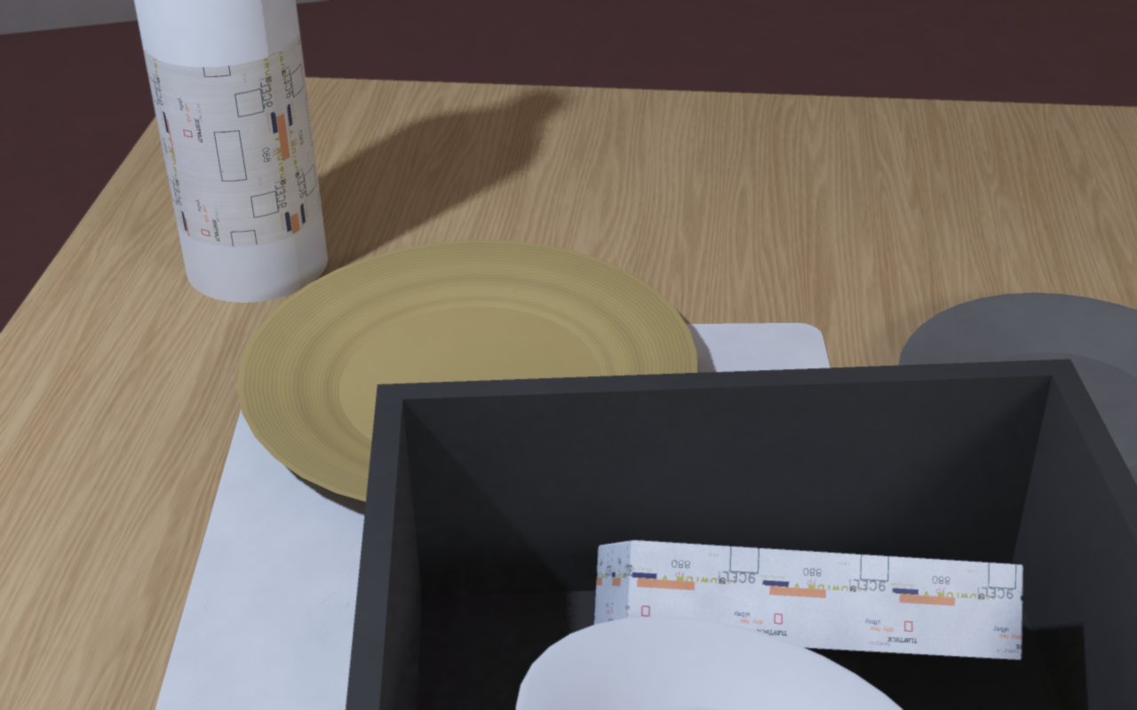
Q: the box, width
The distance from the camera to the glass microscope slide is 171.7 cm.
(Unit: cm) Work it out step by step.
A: Distance ≈ 58.6 cm
Opposite edges: (807, 647), (813, 552)
Span in the image = √((813 - 807)² + (647 - 552)²) = 95 px
Focal length ≈ 1520 px
Actual span = distance · span in the image / focal length = 58.6 · 95 / 1520 = 3.7 cm
